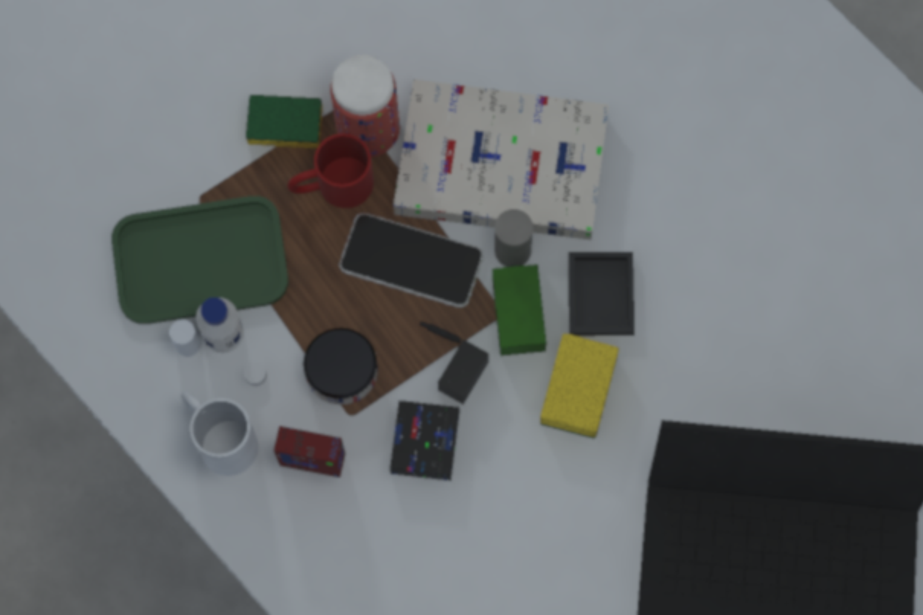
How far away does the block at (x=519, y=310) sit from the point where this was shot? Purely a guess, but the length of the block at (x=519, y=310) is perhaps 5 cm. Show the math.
Real span ~ 10.1 cm
Opposite edges: (514, 267), (523, 352)
Span in pixels = sqrt((523 - 514)**2 + (352 - 267)**2) = 85 px
Focal length ~ 2300 px
Distance from the camera = focal length * real span / span in pixels = 2300 * 10.1 / 85 = 273.3 cm
